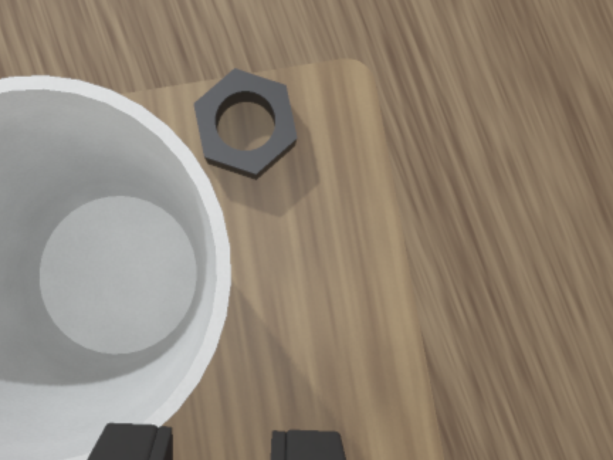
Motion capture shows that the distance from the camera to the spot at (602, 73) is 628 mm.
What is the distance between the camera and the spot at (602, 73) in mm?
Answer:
628
